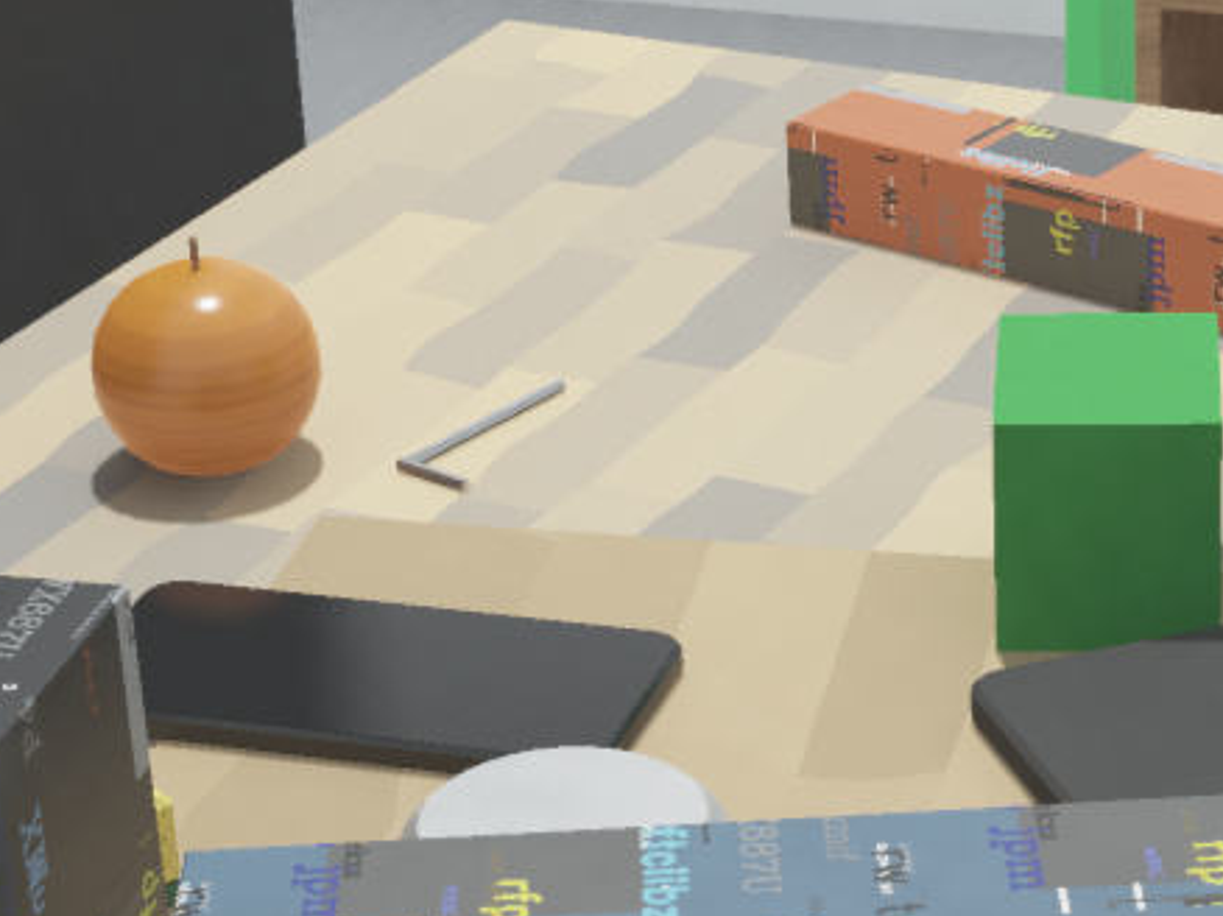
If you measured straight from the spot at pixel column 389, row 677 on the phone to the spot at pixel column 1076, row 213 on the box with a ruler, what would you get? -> It comes to 33.3 centimetres.
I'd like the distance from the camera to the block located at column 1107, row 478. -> 114.7 centimetres, roughly.
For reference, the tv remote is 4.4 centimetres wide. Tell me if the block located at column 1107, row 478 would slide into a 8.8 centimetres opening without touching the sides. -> yep
